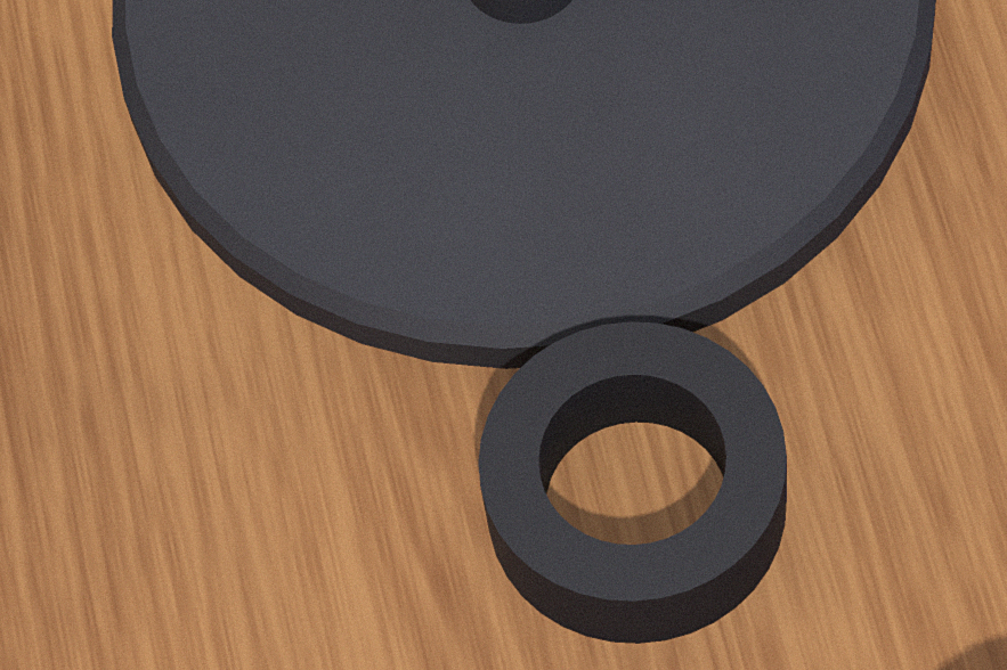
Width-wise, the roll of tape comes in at 5.2 centimeters.
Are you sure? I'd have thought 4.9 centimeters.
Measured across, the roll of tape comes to 5.2 centimeters.
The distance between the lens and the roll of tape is 59.9 centimeters.
